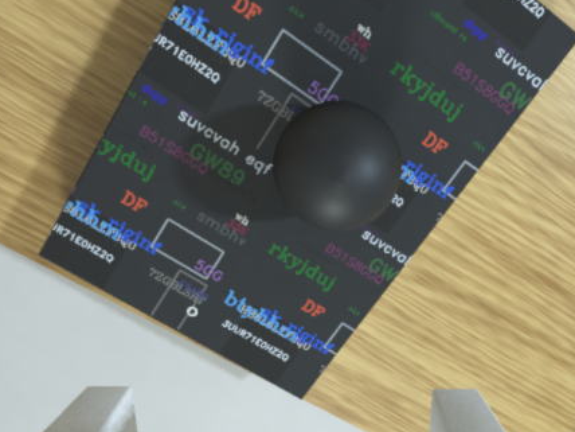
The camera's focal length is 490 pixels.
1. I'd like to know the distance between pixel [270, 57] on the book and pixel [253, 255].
Estimated: 99 millimeters.
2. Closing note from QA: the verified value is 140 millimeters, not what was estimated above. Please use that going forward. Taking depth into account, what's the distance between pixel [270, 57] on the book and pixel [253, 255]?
Straight line: 140 millimeters.
